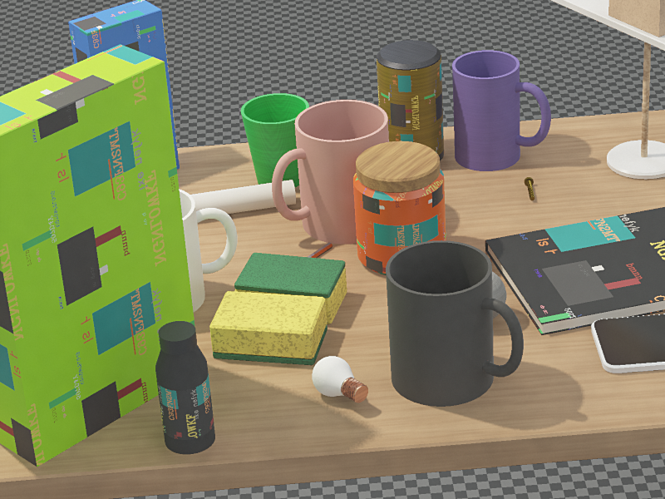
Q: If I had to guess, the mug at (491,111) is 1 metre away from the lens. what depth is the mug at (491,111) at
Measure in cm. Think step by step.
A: Actual size ≈ 9.8 cm
Endpoints: (454, 111), (549, 108)
Size in pixels = √((549 − 454)² + (111 − 108)²) = 95 px
Focal length ≈ 1840 px
Distance = focal length × actual size ÷ size in pixels = 1840 × 9.8 ÷ 95 = 189.8 cm
